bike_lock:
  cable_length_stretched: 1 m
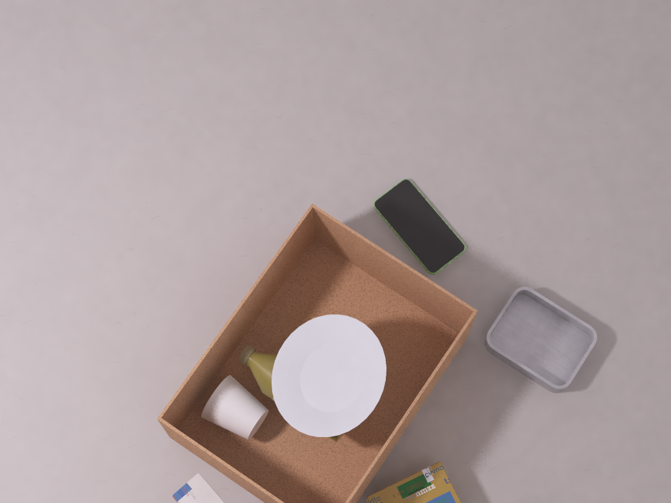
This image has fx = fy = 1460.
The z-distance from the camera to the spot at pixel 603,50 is 2.5 m.
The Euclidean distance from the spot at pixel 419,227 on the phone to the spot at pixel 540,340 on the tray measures 0.3 m.
